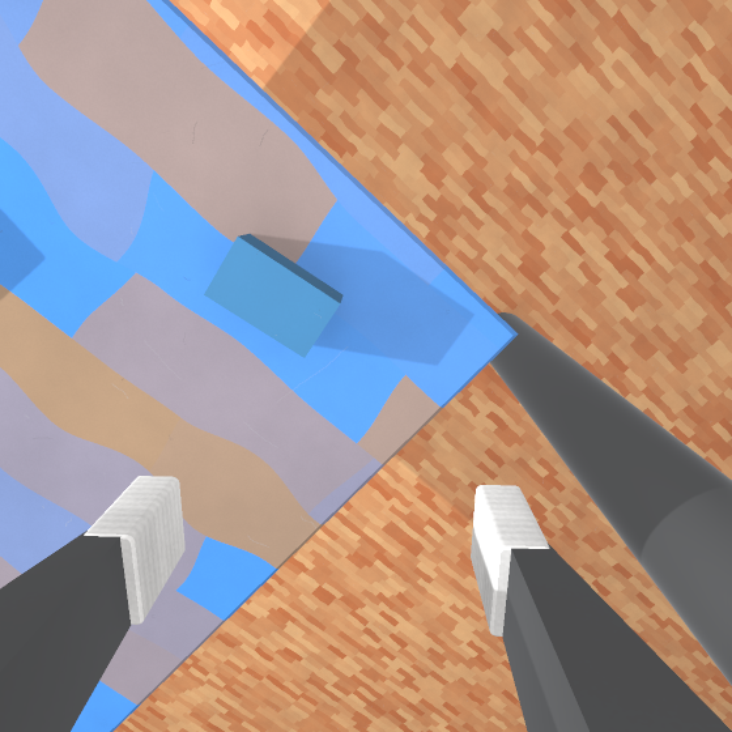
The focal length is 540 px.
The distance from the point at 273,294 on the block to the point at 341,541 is 96.5 centimeters.
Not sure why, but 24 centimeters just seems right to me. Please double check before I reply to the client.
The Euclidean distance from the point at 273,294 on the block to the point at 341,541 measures 96.5 centimeters.
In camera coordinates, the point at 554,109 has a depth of 86.1 centimeters.
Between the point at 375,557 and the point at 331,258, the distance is 98.1 centimeters.
